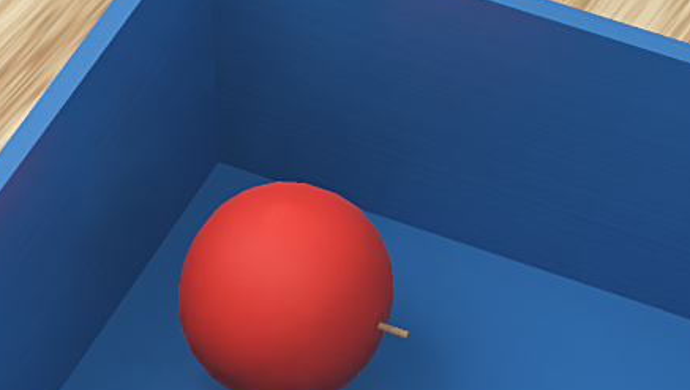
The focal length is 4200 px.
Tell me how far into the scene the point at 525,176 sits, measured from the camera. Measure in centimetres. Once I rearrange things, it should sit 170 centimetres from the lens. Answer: 140 centimetres
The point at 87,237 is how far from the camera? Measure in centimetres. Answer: 137 centimetres
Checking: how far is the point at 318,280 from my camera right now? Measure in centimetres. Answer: 134 centimetres
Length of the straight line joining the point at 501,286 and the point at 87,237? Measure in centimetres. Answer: 15 centimetres
